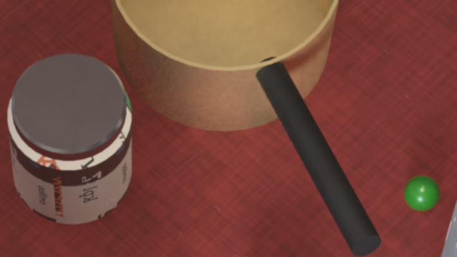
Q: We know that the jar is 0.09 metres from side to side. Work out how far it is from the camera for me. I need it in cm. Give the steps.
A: Actual span ≈ 9.0 cm (from the question)
Edge pixels: (9, 138), (131, 138)
Span in pixels = 131 - 9 = 122 px
Focal length ≈ 2310 px
Depth = focal length · actual span / span in pixels = 2310 · 9.0 / 122 = 170.4 cm
